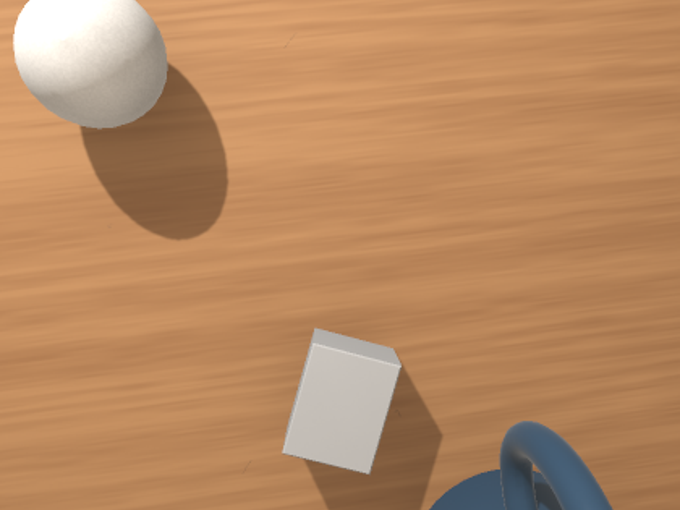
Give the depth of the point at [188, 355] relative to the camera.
Along the camera's viewing axis, the point at [188, 355] is 19.8cm out.

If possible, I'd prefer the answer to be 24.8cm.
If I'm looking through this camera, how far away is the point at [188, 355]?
Measured from the camera, the point at [188, 355] is 19.8cm away.

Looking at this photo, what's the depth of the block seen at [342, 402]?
The block seen at [342, 402] is at a depth of 17.6cm.

